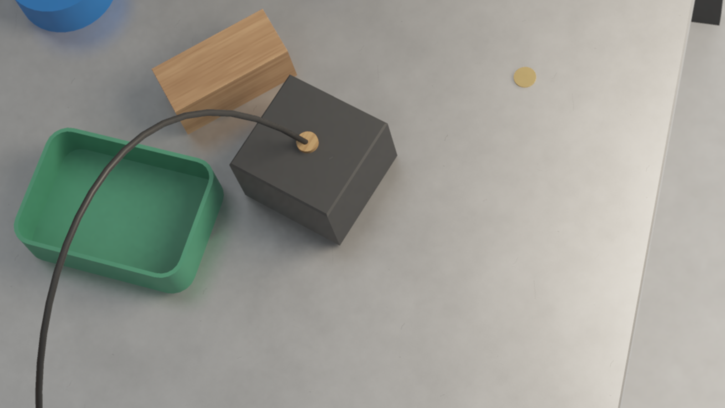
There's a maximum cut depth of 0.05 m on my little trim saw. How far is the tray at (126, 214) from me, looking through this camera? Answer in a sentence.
It's about 1.75 m away.
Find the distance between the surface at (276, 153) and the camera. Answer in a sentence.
It's about 1.67 m away.
